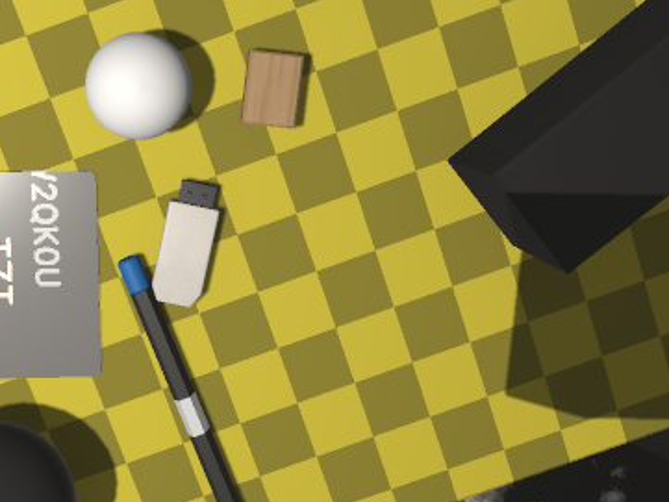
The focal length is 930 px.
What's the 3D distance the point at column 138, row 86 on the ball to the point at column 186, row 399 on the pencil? approx. 13 cm
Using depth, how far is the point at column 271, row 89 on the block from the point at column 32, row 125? approx. 10 cm
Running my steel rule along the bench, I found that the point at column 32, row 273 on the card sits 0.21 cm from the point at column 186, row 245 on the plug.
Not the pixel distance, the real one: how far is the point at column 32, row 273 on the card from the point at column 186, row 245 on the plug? That 0.21 cm doesn't fit this picture. I'd estimate 6 cm.
